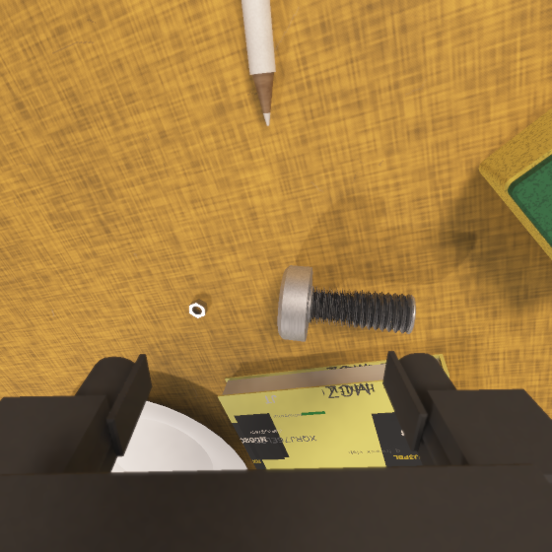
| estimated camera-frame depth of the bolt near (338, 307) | 17 centimeters |
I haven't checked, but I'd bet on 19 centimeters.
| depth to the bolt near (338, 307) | 17 centimeters |
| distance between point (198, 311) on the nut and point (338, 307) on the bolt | 9 centimeters |
